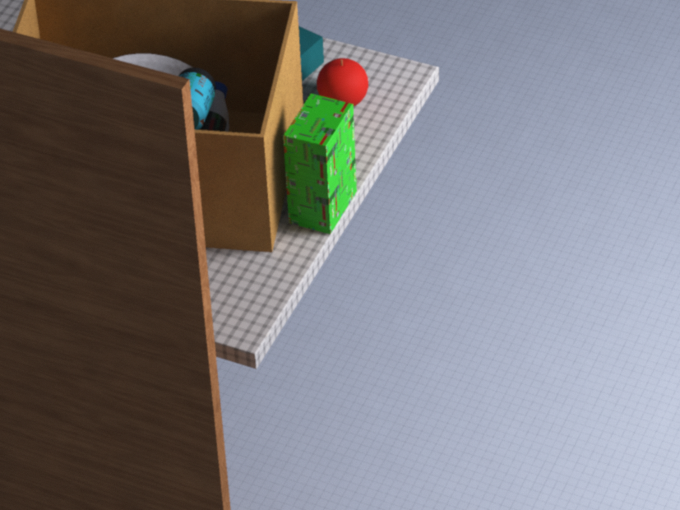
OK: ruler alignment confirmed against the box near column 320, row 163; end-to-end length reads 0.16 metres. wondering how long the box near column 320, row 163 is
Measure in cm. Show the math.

Physical span = 16.0 cm (your figure)
No estimate is needed, so the answer is 16.0 cm.
